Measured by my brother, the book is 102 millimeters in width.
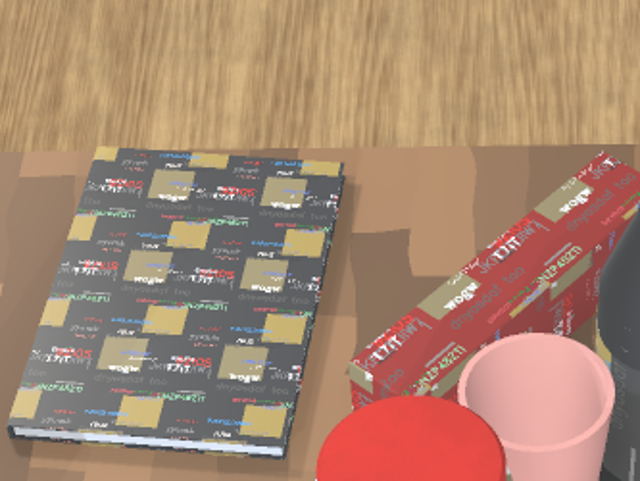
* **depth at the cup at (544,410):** 697 millimeters
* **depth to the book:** 784 millimeters
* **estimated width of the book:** 102 millimeters
